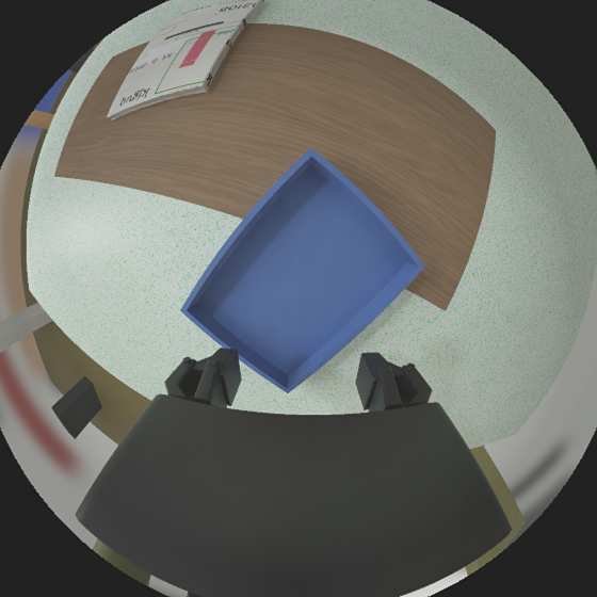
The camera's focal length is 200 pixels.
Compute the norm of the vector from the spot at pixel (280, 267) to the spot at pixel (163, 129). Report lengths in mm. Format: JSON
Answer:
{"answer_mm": 177}
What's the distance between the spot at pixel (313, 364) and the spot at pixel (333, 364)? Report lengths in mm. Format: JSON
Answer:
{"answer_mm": 29}
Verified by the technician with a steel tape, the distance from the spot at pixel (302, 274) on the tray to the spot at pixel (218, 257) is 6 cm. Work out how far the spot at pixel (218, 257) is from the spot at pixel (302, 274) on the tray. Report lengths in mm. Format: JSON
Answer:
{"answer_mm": 60}
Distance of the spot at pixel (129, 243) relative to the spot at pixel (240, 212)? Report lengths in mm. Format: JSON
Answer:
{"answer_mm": 119}
